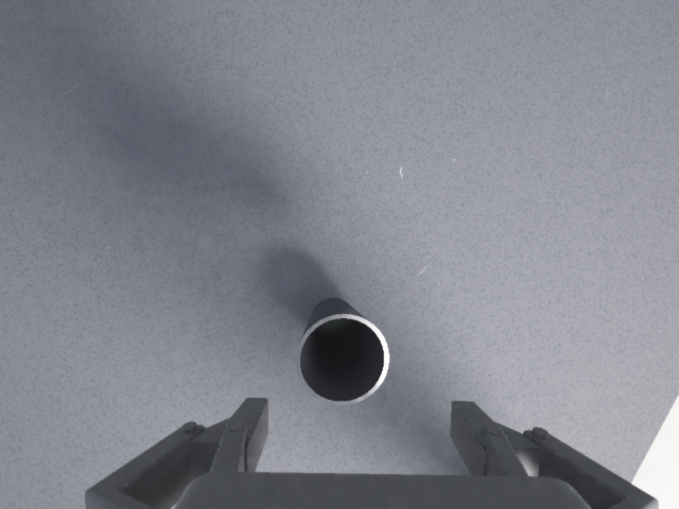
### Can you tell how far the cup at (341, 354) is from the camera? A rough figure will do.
31 centimeters or so.

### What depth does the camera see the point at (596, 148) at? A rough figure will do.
36 centimeters or so.

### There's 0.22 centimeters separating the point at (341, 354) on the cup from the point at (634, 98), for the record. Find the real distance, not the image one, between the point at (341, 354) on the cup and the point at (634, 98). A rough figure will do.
About 42 centimeters, going by the photo. Is 0.22 centimeters a typo?

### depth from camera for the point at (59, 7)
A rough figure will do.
30 centimeters, roughly.

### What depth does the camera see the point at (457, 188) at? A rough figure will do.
I'd say 35 centimeters.

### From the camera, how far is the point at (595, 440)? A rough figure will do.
I'd estimate 38 centimeters.

